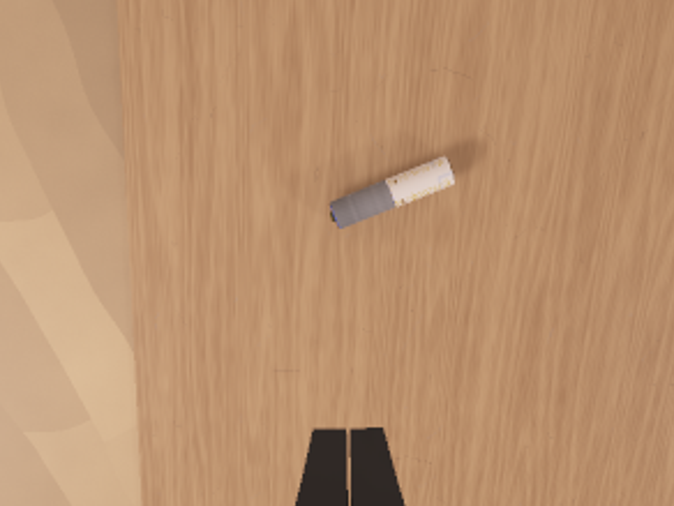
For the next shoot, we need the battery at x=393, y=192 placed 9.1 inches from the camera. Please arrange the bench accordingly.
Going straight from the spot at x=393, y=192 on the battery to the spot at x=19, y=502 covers 8 inches.
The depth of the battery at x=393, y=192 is 8 inches.
